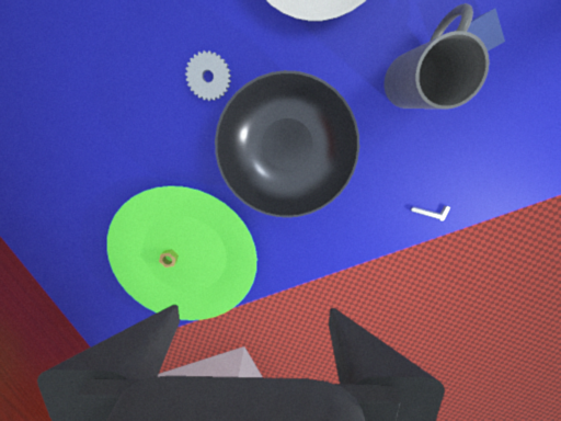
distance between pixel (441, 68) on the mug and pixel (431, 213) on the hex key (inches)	8
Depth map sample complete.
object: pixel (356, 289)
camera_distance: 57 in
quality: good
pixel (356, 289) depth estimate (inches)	57
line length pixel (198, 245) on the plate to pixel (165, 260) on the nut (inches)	2.5
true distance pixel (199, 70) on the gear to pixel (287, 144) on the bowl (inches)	6
